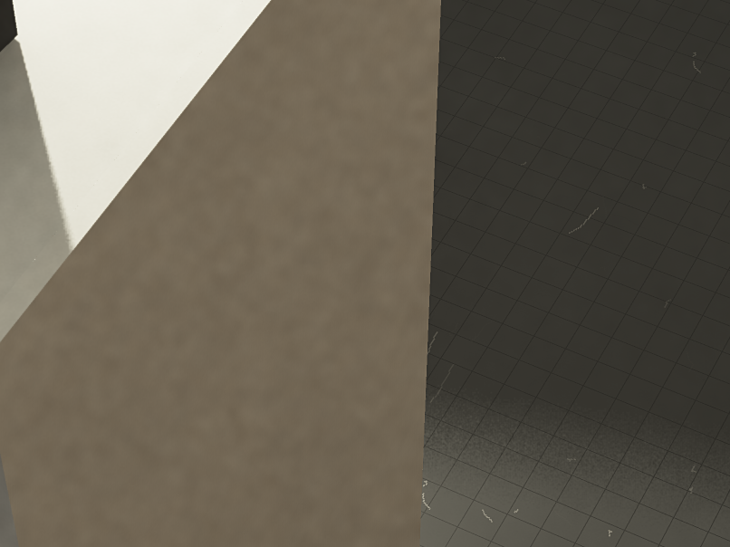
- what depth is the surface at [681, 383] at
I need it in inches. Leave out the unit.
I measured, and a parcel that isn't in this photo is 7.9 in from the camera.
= 42.5
